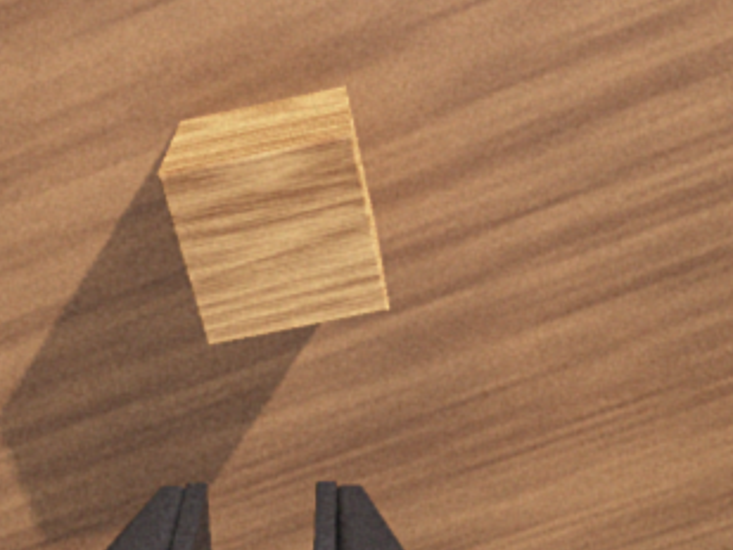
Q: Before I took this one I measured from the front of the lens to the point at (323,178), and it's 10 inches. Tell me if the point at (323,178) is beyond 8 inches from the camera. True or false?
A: True.
